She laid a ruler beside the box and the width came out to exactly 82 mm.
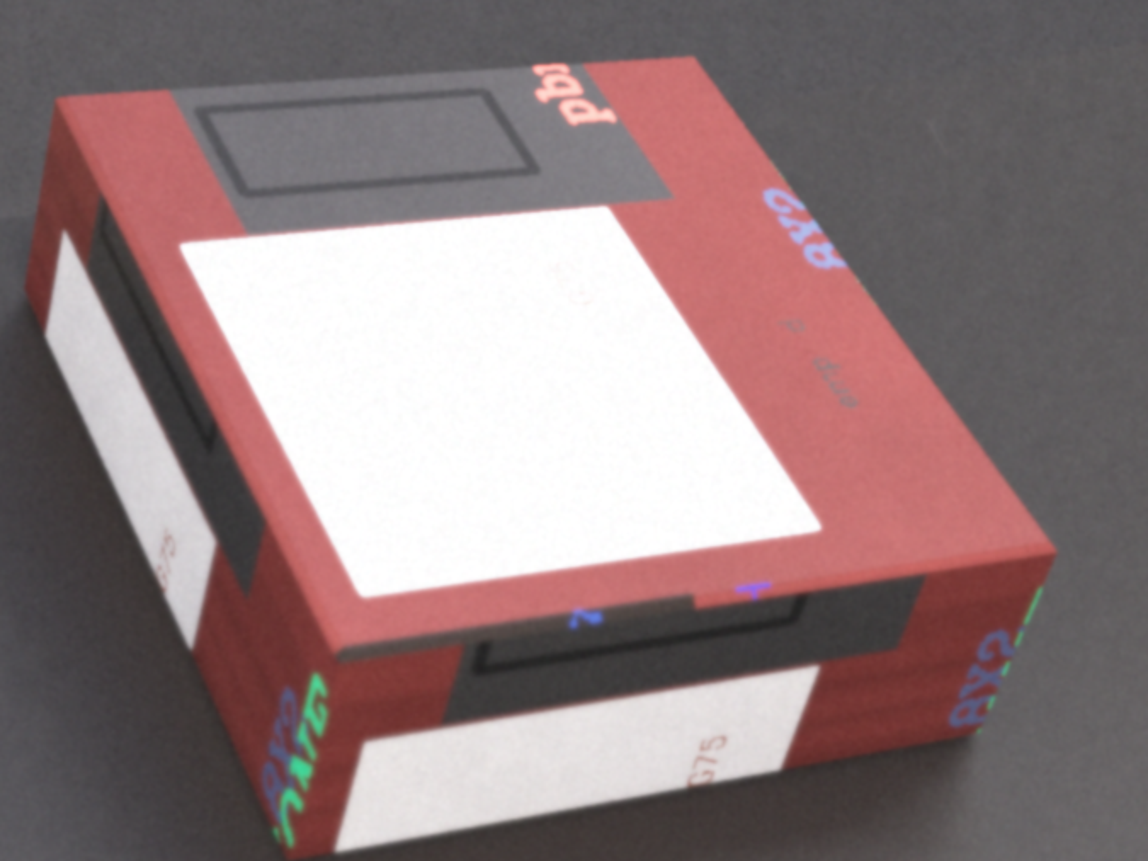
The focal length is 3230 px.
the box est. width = 82 mm
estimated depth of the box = 309 mm
